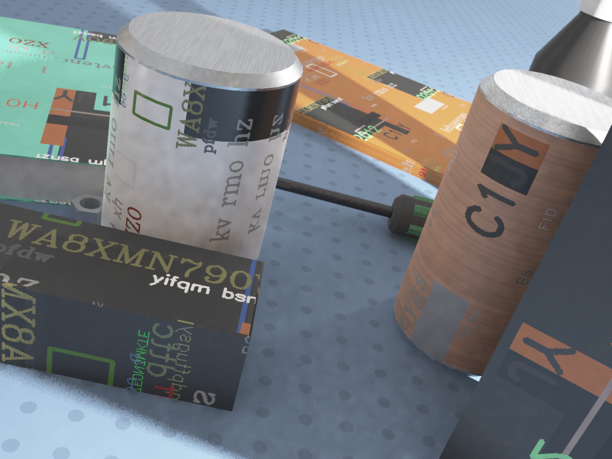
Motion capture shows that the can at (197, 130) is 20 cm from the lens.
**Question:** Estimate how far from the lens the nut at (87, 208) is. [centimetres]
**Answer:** About 27.6 cm

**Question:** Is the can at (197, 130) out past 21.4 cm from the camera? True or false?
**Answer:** False

